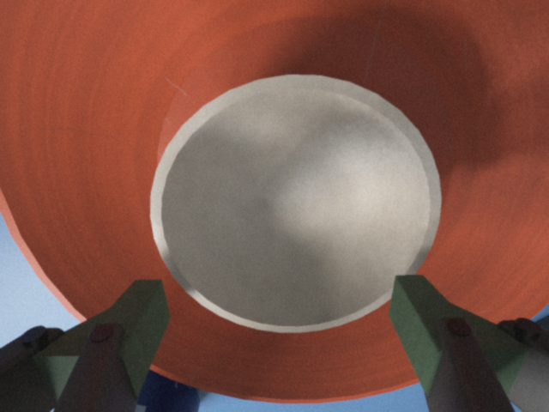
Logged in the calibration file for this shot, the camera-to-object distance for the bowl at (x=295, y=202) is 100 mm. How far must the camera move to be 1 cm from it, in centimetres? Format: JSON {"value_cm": 9}
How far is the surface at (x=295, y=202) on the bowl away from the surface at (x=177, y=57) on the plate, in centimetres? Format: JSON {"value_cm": 5.6}
